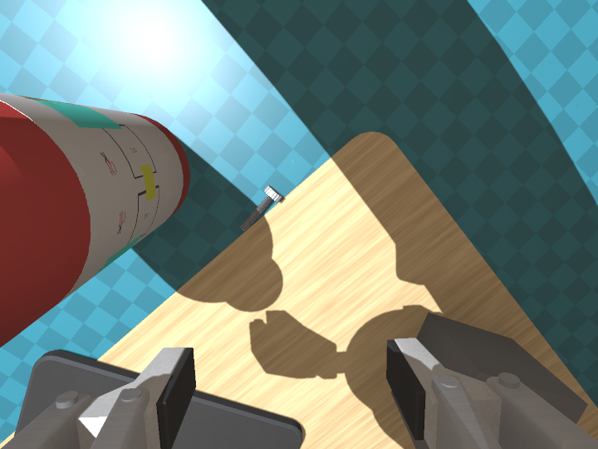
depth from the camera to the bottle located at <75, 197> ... 8 centimeters
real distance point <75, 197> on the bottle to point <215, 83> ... 12 centimeters
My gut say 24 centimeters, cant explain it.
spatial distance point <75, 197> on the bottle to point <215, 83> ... 12 centimeters
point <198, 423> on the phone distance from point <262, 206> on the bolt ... 13 centimeters
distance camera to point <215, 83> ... 18 centimeters
